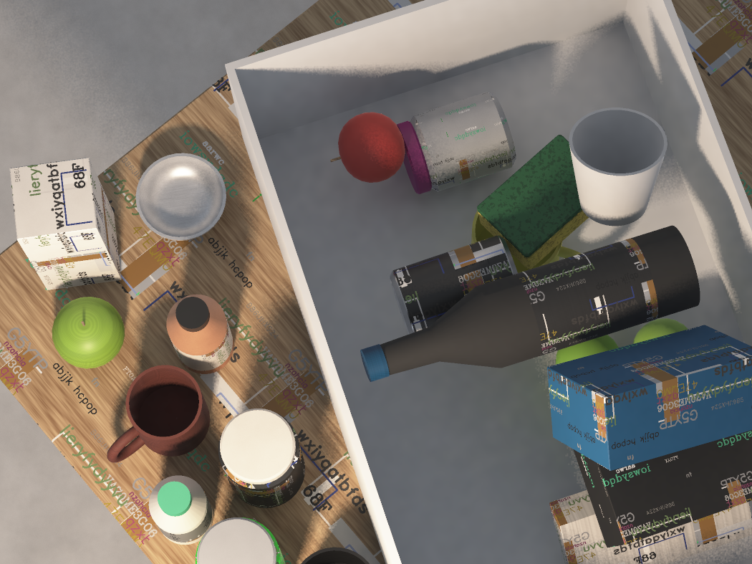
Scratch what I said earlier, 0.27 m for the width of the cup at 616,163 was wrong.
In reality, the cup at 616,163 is 0.08 m wide.
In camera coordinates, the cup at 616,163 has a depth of 2.35 m.
